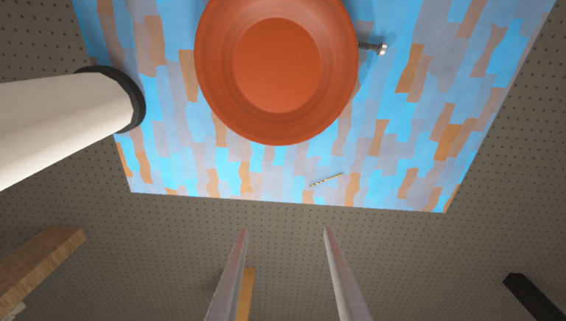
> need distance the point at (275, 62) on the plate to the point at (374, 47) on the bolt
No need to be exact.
12 centimetres
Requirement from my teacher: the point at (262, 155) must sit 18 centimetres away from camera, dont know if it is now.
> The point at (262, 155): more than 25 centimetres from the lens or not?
yes
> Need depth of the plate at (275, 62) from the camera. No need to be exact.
29 centimetres
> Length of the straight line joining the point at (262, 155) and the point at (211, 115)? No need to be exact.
10 centimetres
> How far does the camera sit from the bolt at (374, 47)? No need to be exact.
28 centimetres
